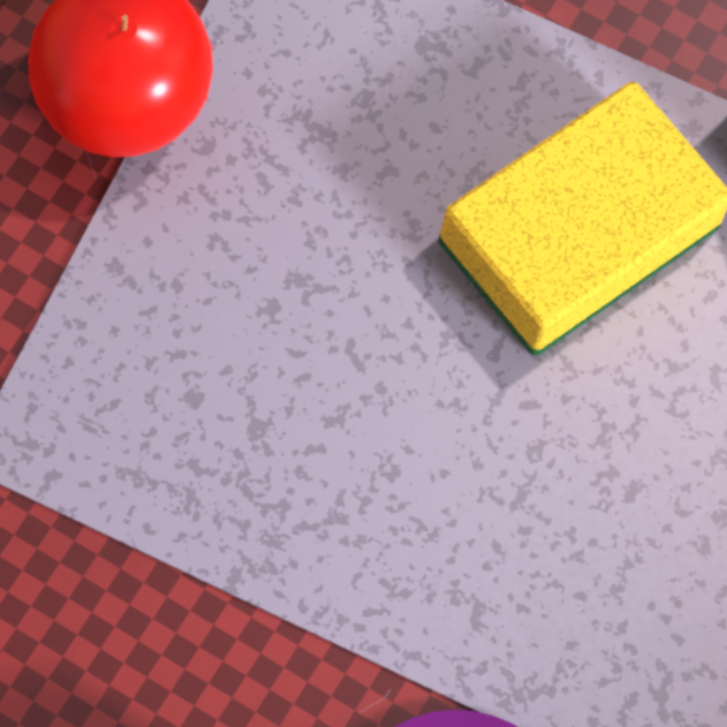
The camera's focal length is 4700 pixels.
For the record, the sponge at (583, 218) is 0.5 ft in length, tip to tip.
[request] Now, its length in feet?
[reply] The answer is 0.5 ft.
